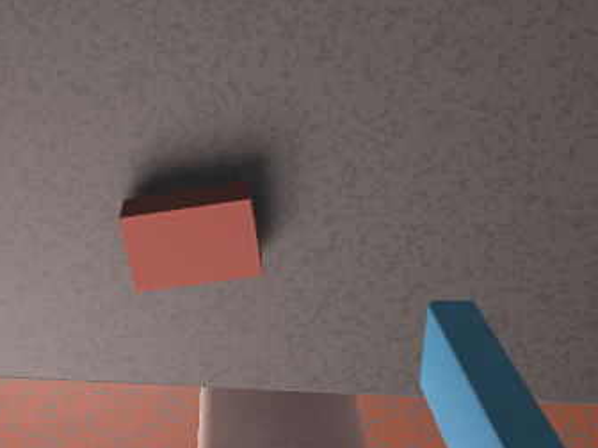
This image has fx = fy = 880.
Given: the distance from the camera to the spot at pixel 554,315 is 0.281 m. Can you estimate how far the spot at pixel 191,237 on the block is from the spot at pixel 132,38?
0.057 m.
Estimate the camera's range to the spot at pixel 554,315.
0.281 m.
